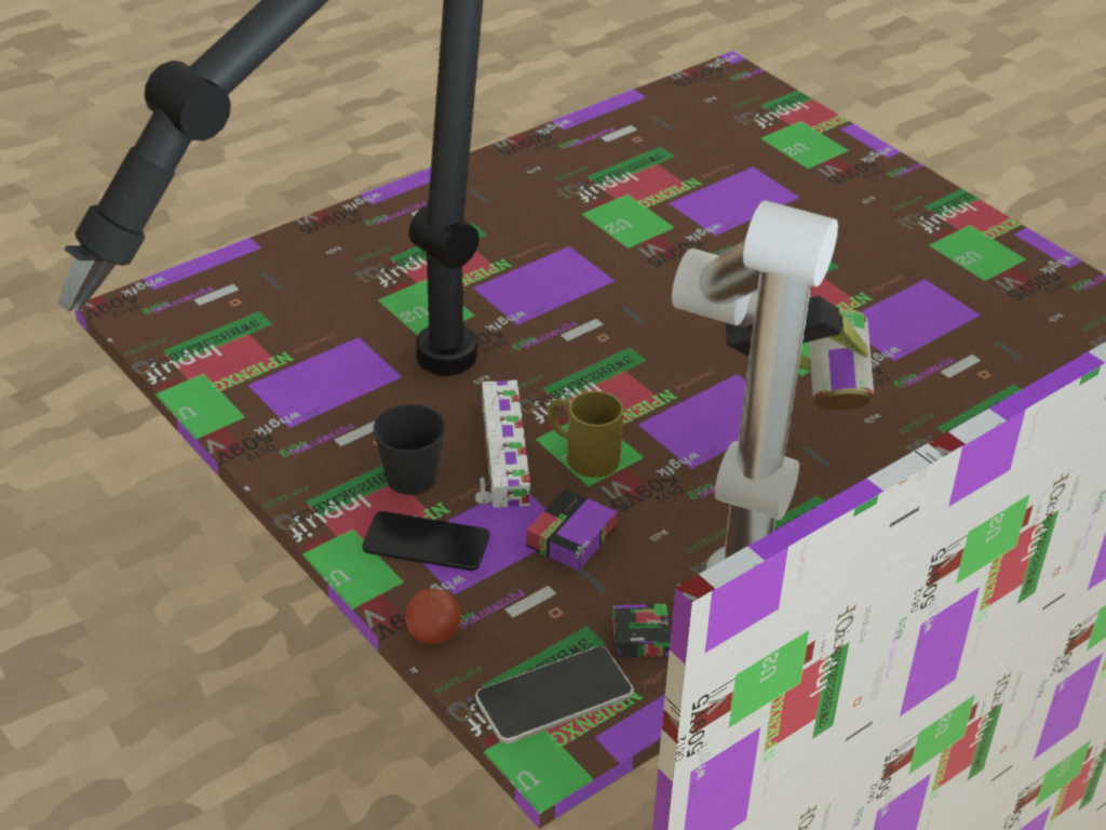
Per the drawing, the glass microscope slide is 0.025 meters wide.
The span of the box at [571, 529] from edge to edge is 0.08 meters.
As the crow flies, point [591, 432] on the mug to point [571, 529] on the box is 0.13 meters.
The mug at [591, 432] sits 2.12 meters from the camera.
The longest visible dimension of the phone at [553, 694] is 0.16 meters.
